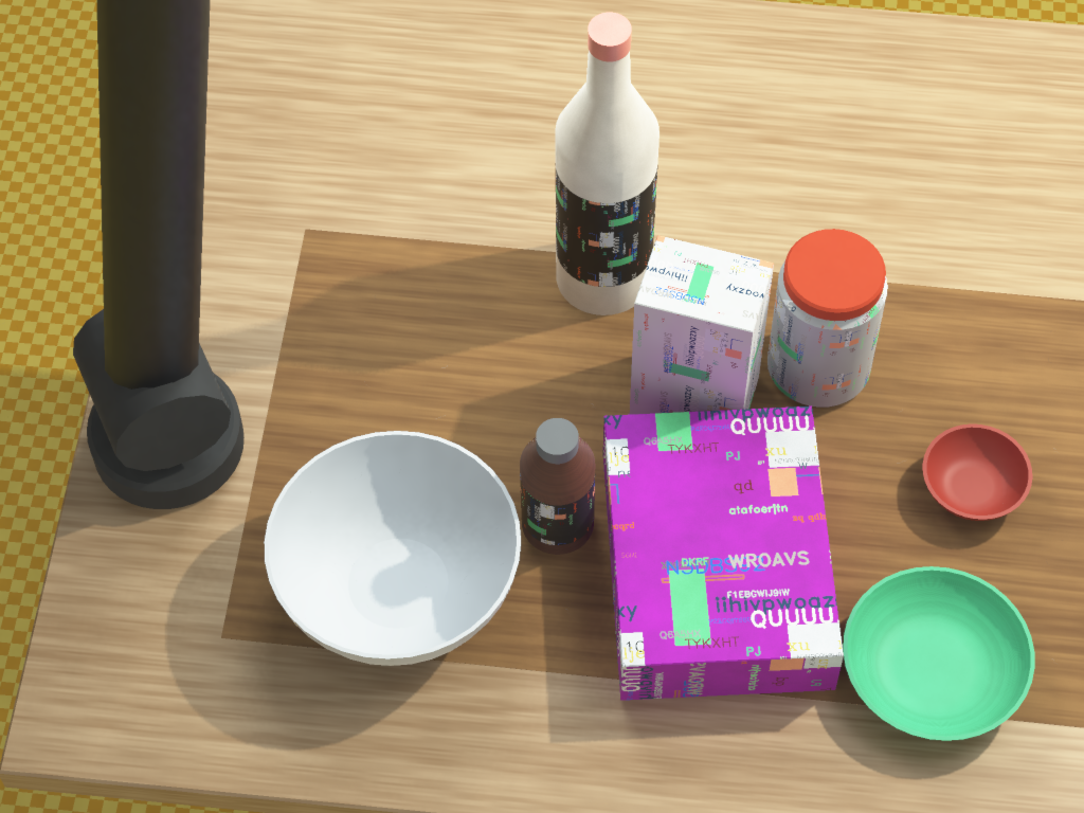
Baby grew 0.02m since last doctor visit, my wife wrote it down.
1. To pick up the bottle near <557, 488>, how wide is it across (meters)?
The bottle near <557, 488>: about 0.05m.
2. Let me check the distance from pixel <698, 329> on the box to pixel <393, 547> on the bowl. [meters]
About 0.28m apart.
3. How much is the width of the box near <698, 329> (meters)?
Probably around 0.1m.
